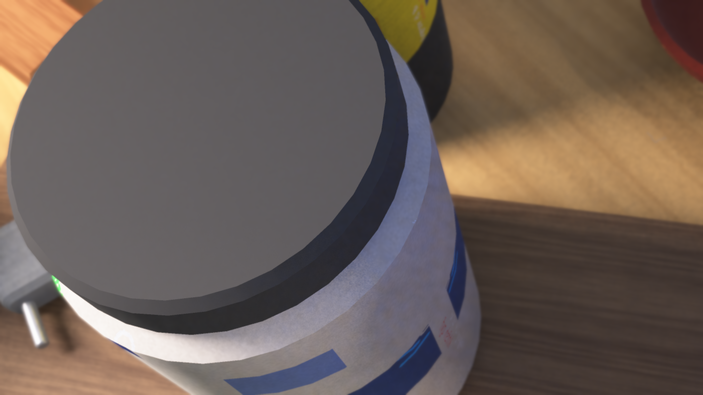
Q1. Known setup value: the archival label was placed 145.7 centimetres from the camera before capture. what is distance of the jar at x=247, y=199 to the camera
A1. The camera is separated from the jar at x=247, y=199 by 16.5 centimetres.

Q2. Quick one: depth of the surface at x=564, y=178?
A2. The range from the camera to the surface at x=564, y=178 is 29.5 centimetres.

